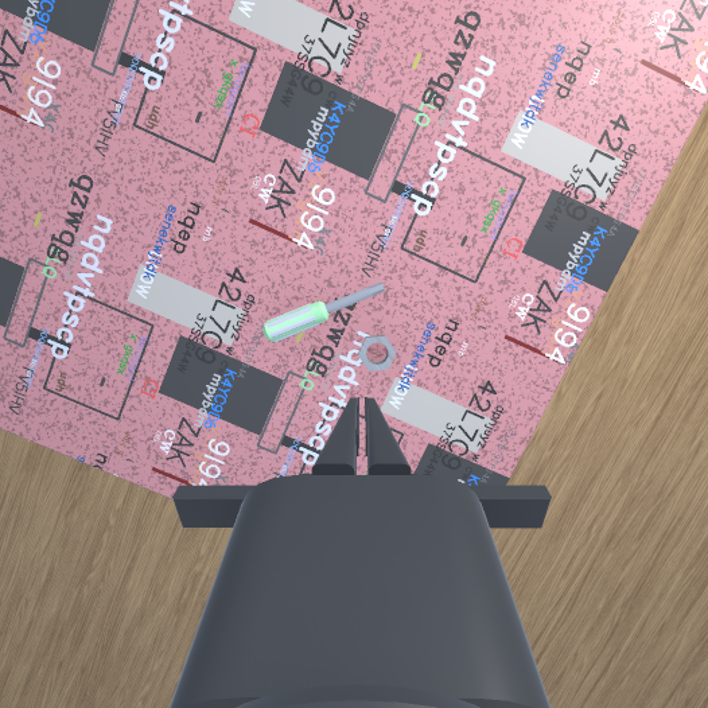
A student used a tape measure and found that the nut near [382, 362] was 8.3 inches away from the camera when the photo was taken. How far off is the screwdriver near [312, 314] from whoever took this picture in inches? That's 8.1 inches.
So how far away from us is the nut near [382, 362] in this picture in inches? The stated value is 8.3 inches.
